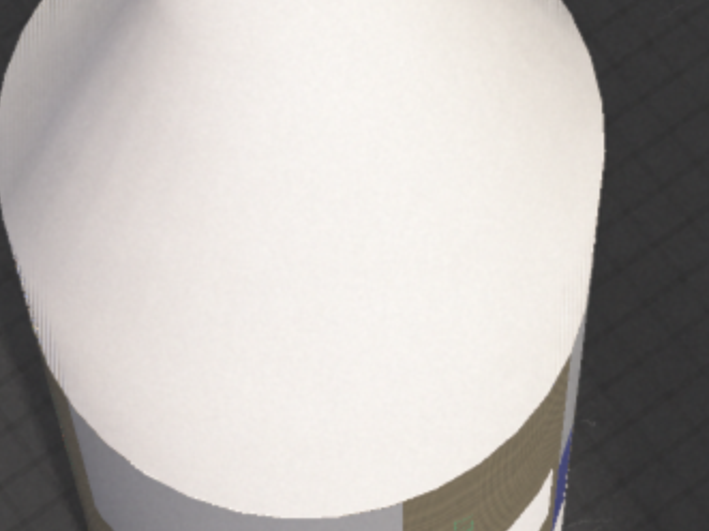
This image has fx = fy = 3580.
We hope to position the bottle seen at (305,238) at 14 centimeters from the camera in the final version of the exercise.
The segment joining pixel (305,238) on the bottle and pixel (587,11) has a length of 25.7 centimeters.
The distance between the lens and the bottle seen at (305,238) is 41 centimeters.
